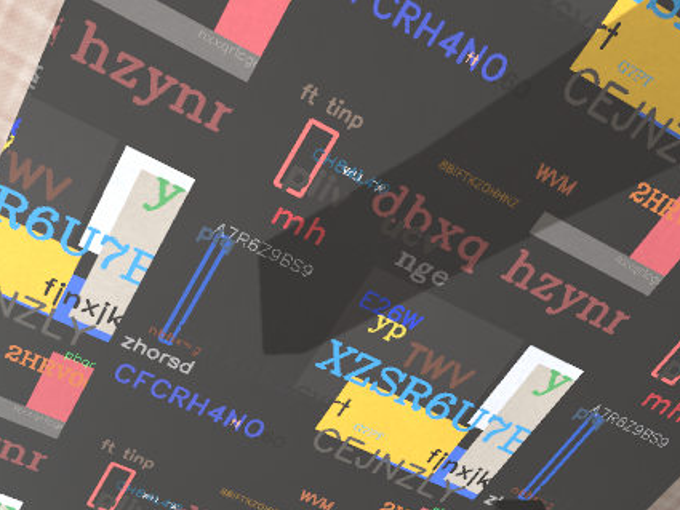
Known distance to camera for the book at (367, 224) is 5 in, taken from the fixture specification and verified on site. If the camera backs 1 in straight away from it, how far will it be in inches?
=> 6 in.
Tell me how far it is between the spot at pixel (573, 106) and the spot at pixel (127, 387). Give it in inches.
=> 4 in.
